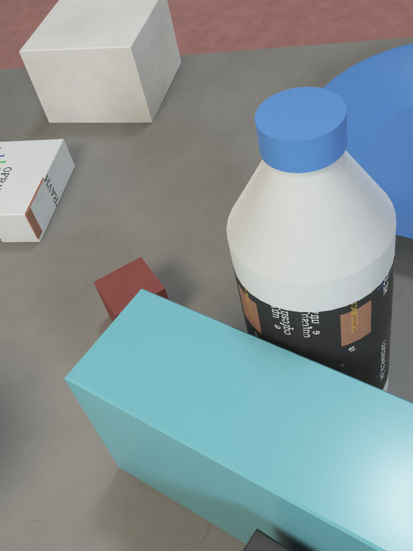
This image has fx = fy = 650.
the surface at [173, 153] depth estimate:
481 millimeters
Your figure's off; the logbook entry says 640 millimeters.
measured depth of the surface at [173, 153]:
640 millimeters
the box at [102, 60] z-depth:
636 millimeters
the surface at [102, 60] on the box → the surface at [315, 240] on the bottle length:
419 millimeters
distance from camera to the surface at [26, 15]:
3497 millimeters
